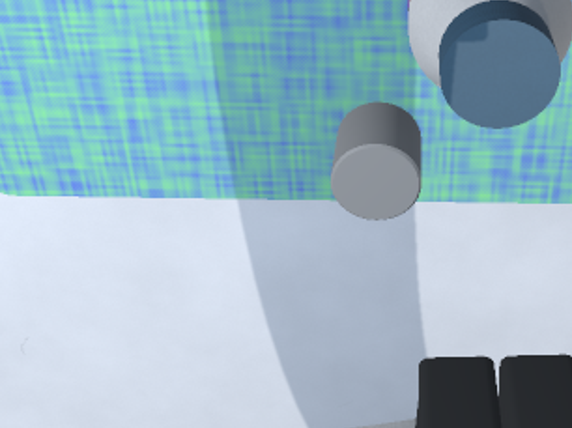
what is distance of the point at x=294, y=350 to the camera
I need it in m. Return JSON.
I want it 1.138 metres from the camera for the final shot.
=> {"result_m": 0.405}
